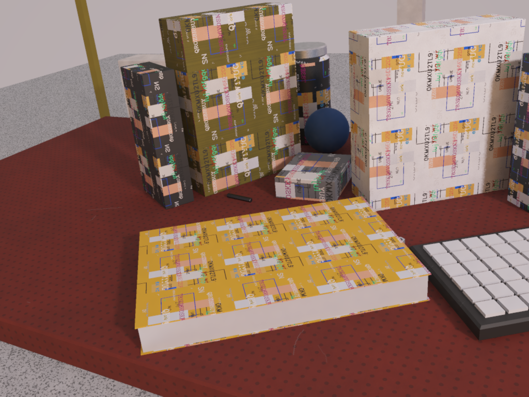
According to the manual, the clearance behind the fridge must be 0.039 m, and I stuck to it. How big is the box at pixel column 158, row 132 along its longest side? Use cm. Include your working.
Depth ~ 66.9 cm
Endpoints: (145, 62), (173, 207)
Span in the image = sqrt((173 - 145)**2 + (207 - 62)**2) = 148 px
Focal length ~ 540 px
True span = depth * span in the image / focal length = 66.9 * 148 / 540 = 18.3 cm
